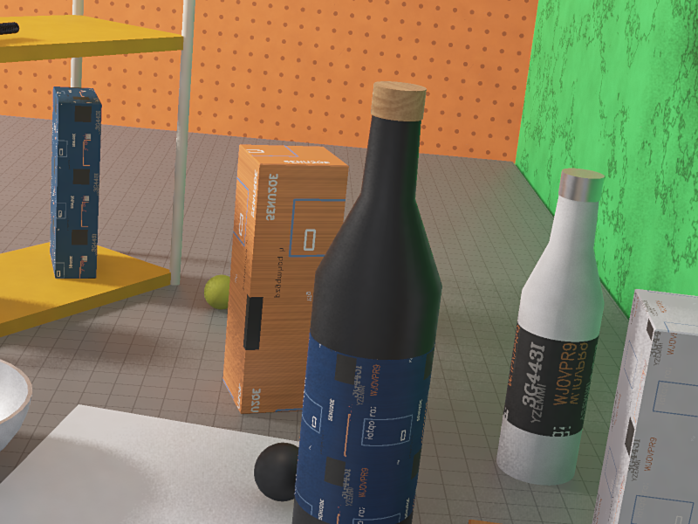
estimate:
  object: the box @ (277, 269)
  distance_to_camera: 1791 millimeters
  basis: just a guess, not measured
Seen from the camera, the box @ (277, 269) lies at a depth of 884 millimeters.
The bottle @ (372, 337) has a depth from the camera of 650 millimeters.
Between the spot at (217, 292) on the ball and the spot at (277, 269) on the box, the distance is 245 millimeters.
